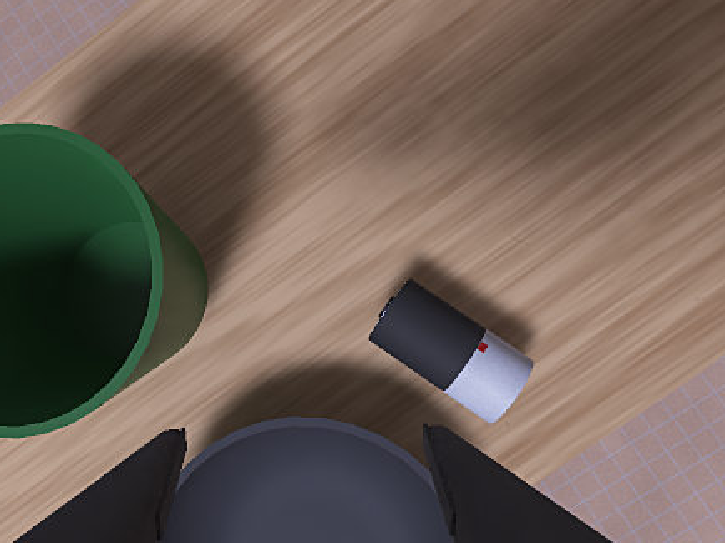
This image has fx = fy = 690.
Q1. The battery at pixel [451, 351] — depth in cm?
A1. 22.7 centimetres

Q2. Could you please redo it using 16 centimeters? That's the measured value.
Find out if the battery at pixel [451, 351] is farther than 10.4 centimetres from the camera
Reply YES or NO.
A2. YES

